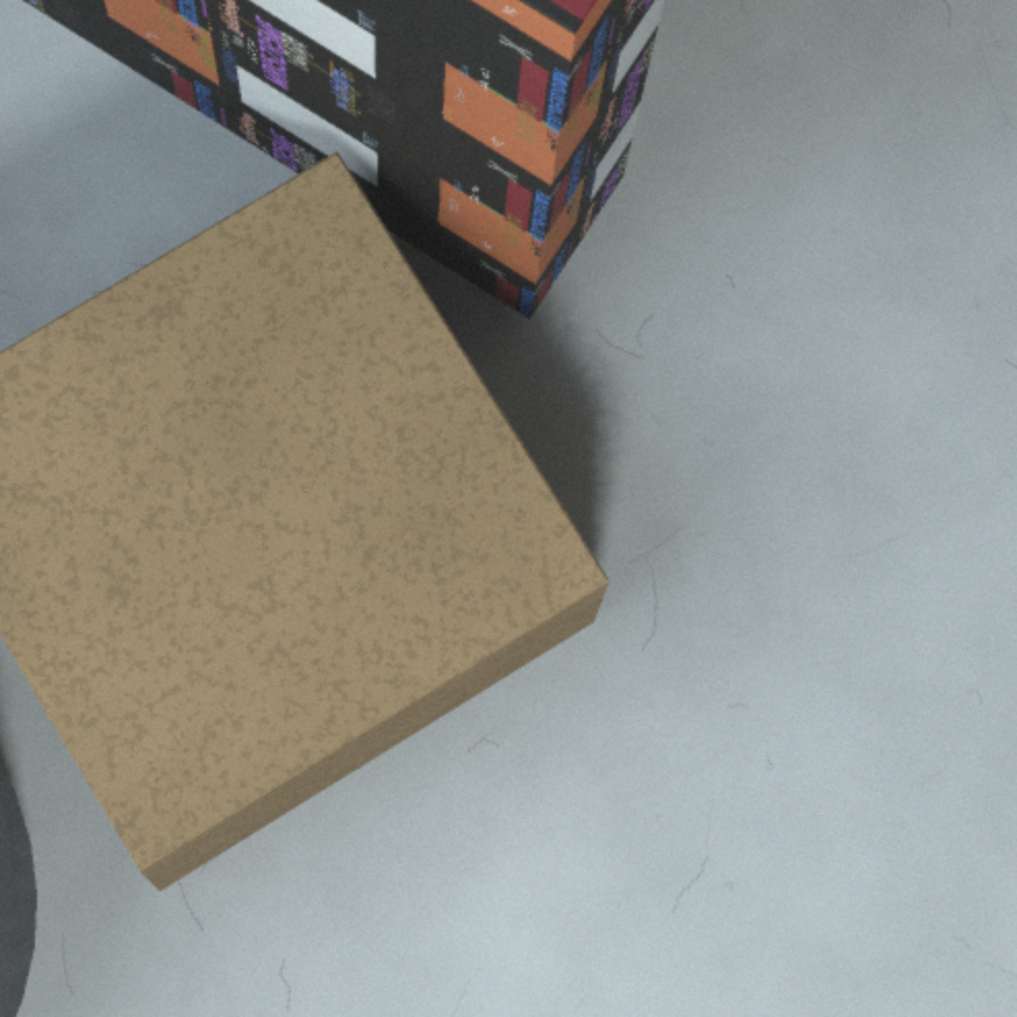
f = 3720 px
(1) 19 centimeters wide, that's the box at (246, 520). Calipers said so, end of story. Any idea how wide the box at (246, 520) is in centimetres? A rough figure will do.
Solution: 19
